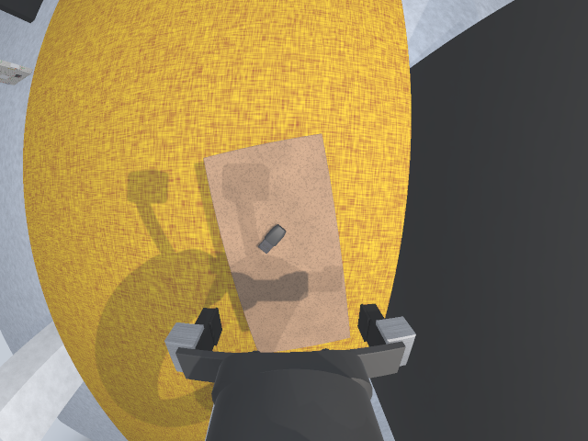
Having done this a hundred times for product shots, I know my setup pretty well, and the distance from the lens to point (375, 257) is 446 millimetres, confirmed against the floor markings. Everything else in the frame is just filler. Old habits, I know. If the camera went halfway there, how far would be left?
223 millimetres
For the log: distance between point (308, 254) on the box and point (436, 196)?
about 818 millimetres
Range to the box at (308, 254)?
about 322 millimetres
